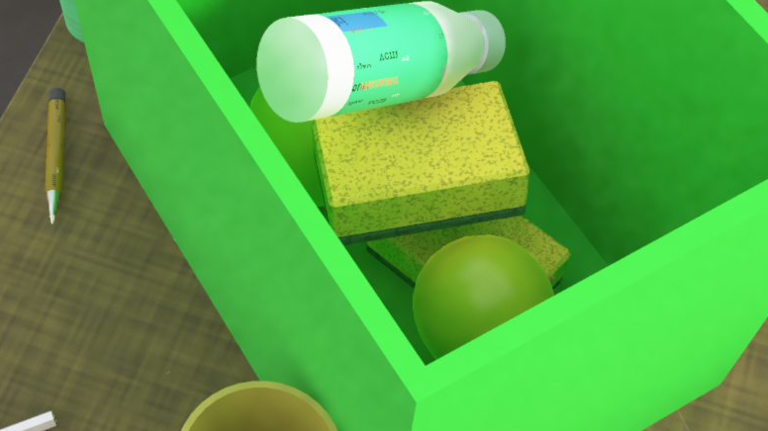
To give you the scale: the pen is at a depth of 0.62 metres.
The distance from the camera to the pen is 0.62 metres.
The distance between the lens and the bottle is 0.477 metres.
